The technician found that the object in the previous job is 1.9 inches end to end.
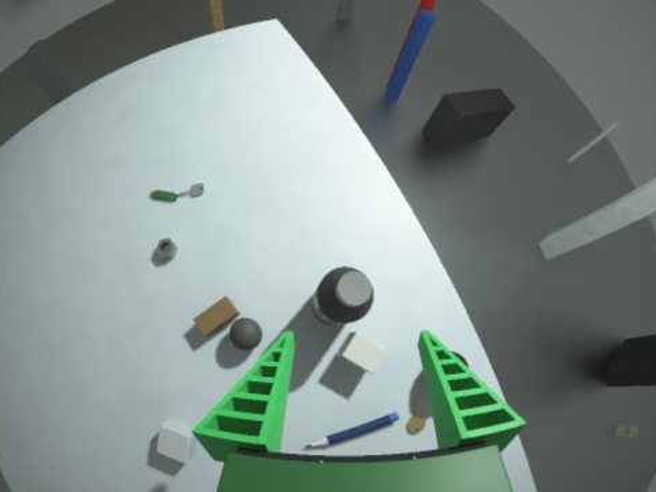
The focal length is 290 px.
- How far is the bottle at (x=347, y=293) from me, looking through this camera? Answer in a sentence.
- The camera is separated from the bottle at (x=347, y=293) by 9.6 inches.
